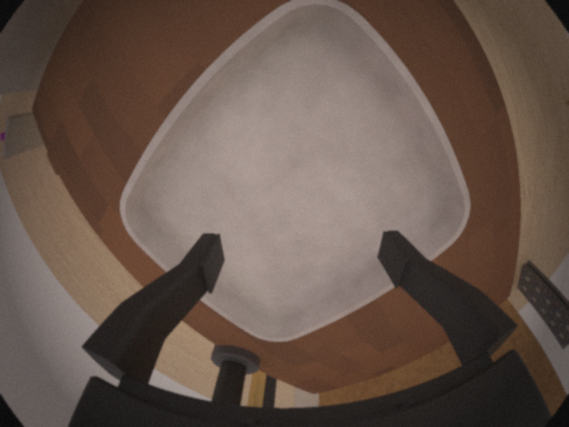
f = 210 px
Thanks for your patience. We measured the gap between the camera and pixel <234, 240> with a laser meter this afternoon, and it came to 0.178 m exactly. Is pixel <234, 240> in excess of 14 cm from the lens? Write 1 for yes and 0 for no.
1
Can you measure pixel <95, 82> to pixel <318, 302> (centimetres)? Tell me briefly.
Straight line: 33.2 cm.
